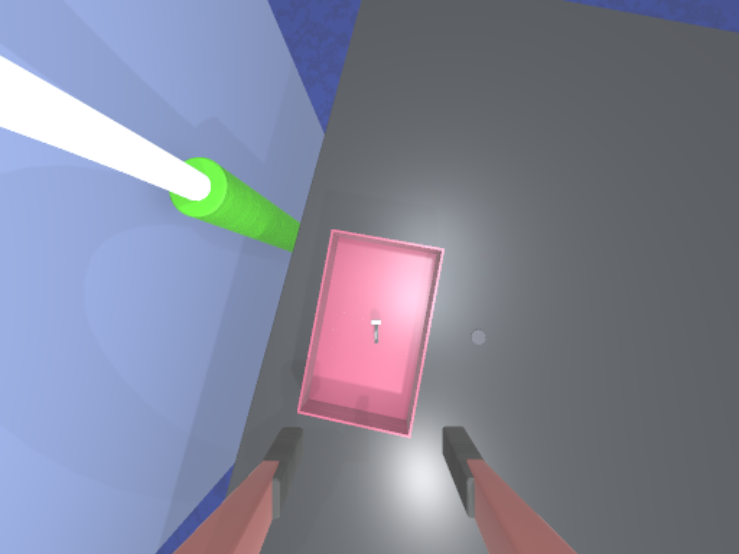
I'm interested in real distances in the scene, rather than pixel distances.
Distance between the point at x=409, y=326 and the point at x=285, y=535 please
about 13.9 inches
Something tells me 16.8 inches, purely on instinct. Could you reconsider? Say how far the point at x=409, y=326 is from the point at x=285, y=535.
about 13.9 inches
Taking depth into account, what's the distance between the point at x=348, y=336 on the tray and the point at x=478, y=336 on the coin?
about 7.2 inches
